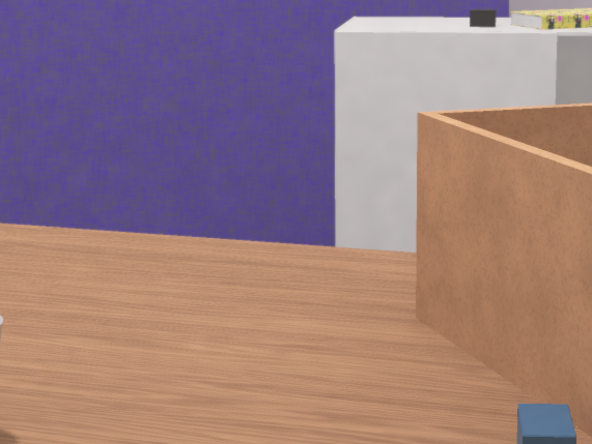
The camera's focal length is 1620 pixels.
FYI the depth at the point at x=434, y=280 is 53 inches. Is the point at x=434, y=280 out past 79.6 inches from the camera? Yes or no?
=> No
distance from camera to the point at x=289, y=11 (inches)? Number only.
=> 215.4
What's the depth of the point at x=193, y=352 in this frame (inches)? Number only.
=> 51.1
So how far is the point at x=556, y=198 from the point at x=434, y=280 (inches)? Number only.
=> 9.7
